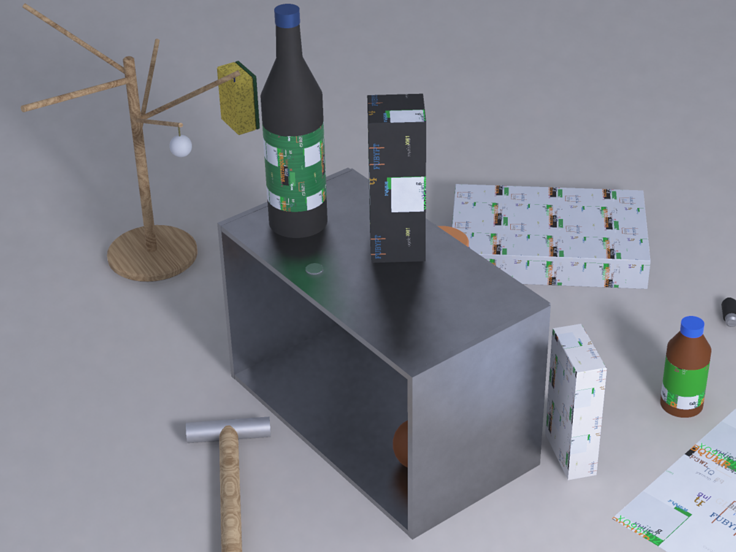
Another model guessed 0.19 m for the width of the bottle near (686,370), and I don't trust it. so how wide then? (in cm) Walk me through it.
Depth ≈ 199.2 cm
Endpoints: (665, 363), (708, 369)
Size in the image = √((708 - 665)² + (369 - 363)²) = 43 px
Focal length ≈ 1520 px
Actual size = depth × size in the image / focal length = 199.2 × 43 / 1520 = 5.6 cm
